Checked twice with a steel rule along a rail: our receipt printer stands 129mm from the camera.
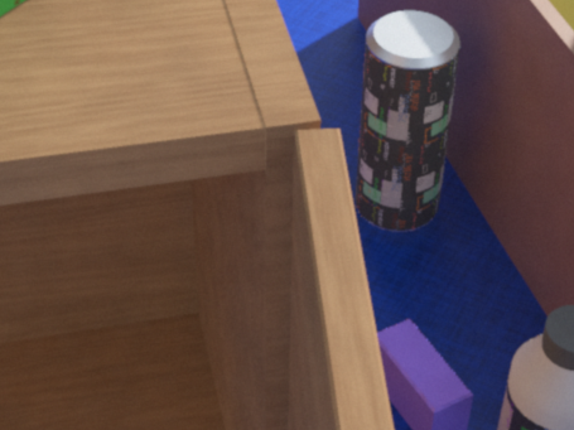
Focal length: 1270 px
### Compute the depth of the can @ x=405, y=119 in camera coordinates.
726mm.

